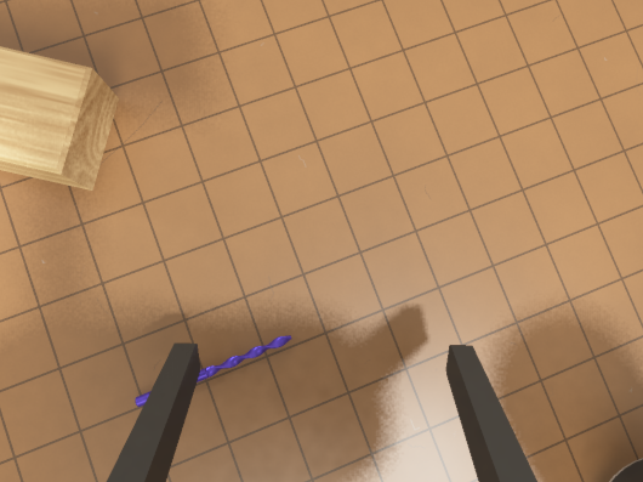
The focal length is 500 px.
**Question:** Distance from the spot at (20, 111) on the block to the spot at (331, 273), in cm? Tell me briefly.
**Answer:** Approximately 11.3 centimeters.

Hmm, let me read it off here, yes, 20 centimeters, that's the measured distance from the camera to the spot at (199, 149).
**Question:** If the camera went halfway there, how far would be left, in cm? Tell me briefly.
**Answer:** That comes to 10 centimeters.

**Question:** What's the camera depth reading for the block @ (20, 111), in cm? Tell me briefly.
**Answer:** That's 16.7 centimeters.

